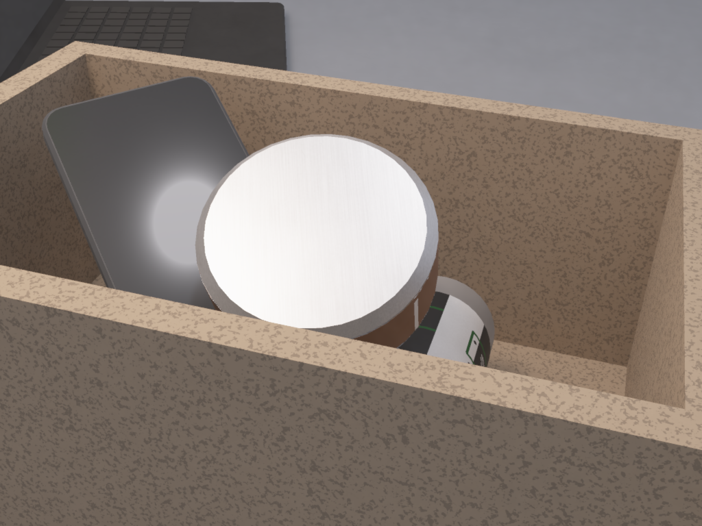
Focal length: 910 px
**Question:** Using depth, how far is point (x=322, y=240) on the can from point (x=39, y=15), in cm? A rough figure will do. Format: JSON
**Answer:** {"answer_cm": 58}

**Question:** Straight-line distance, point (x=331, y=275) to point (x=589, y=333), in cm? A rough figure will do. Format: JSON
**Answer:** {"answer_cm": 17}

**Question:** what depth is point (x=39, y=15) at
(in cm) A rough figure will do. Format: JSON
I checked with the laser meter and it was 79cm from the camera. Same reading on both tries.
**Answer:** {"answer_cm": 79}

